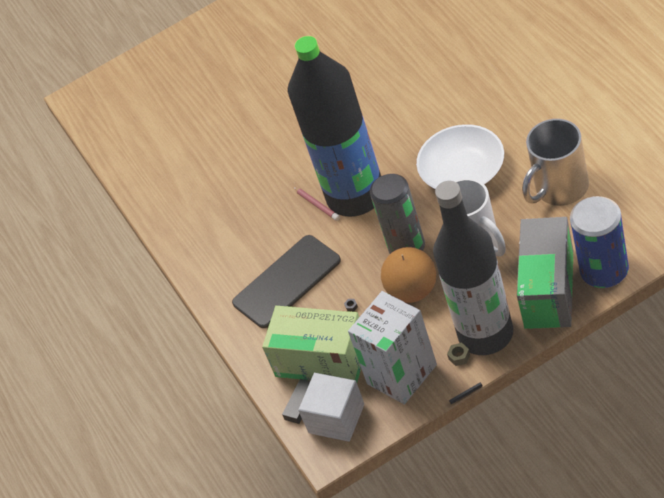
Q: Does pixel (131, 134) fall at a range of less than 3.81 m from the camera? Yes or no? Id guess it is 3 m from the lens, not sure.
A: yes
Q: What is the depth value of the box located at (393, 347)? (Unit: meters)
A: 2.26 m
